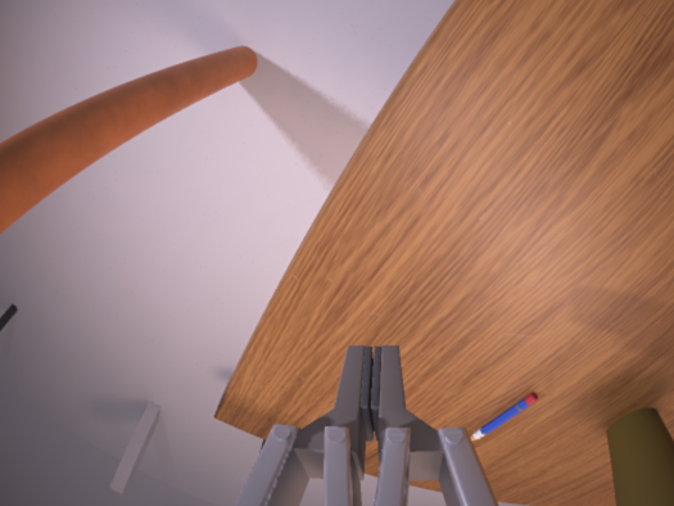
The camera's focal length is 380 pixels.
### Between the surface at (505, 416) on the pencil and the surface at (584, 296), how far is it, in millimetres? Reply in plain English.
Estimated: 124 mm.

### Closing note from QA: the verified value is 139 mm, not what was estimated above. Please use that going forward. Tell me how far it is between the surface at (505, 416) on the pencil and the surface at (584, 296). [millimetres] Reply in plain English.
139 mm, as you mentioned.

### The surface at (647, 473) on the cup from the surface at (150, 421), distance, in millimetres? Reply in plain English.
I get 2816 mm.

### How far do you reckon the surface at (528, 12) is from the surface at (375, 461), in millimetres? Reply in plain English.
I get 423 mm.

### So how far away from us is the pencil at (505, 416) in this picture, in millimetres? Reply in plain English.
That's 285 mm.

